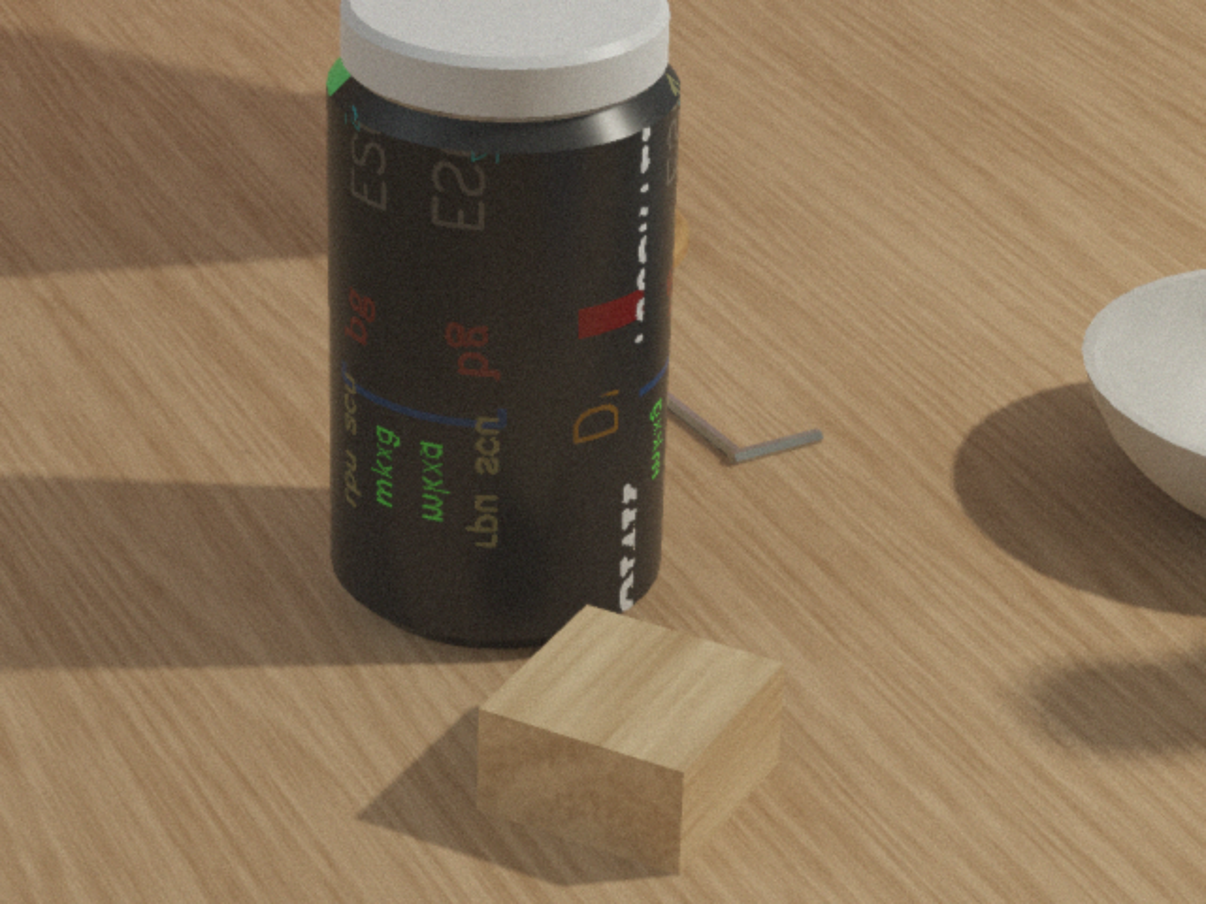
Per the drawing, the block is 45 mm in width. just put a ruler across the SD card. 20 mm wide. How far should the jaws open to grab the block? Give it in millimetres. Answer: 45 mm
